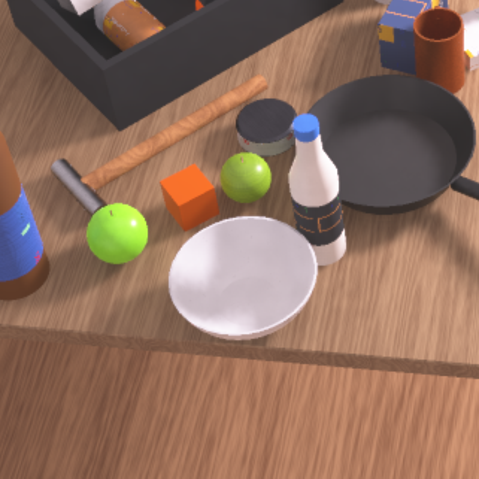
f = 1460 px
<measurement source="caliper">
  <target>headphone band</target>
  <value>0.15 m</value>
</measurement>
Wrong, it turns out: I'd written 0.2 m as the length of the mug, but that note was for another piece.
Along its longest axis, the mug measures 0.1 m.
